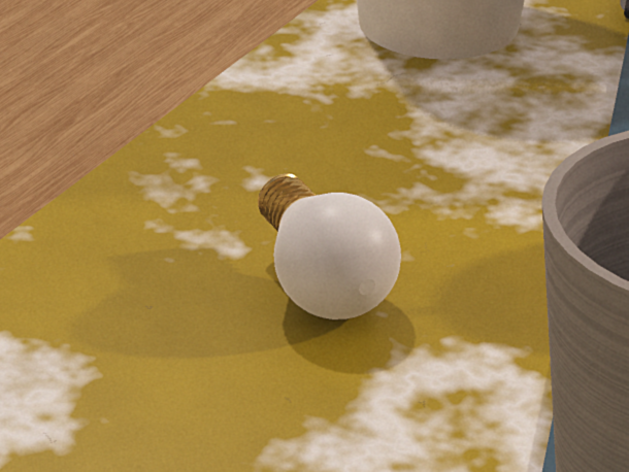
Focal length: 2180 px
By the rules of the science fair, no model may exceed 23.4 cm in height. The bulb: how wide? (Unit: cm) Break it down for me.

Depth ≈ 64.9 cm
Opposite edges: (274, 257), (392, 225)
Size in the image = √((392 - 274)² + (257 - 225)²) = 122 px
Actual size = depth × size in the image / focal length = 64.9 × 122 / 2180 = 3.6 cm
